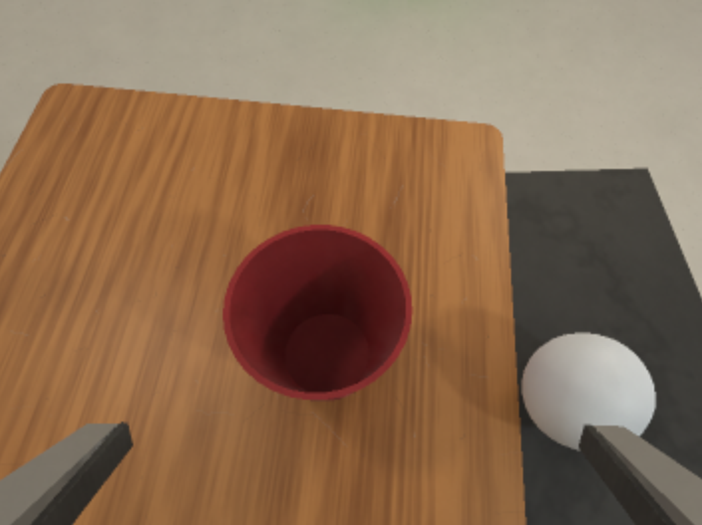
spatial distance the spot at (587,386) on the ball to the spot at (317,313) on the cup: 16.4 cm
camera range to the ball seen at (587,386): 19.2 cm
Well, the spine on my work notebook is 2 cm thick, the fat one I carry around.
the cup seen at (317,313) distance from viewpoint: 26.9 cm
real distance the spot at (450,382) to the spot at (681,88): 156.6 cm
